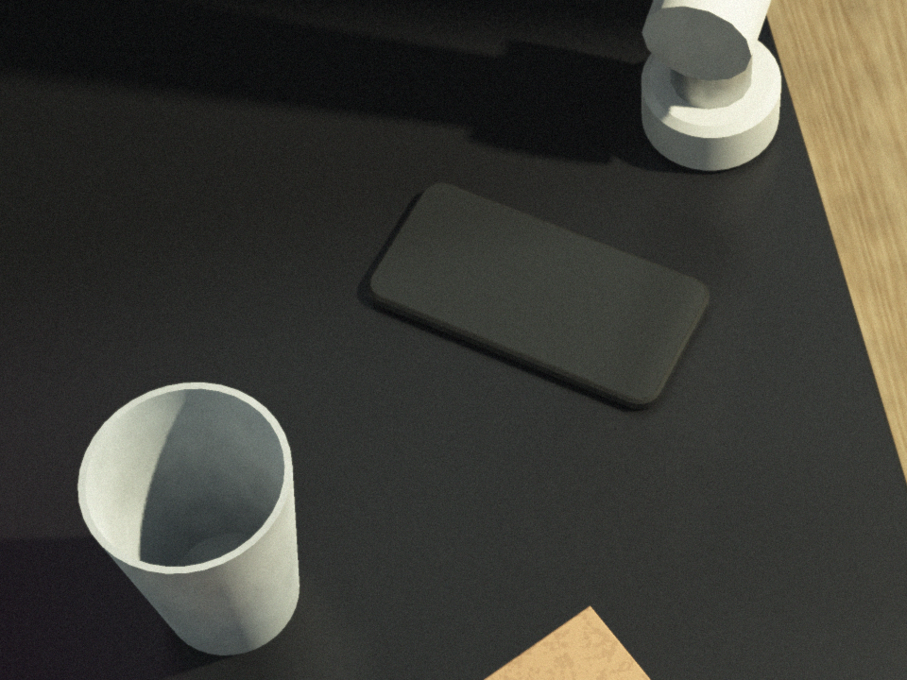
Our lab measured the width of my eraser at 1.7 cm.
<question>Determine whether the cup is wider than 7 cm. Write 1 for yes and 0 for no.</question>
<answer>1</answer>
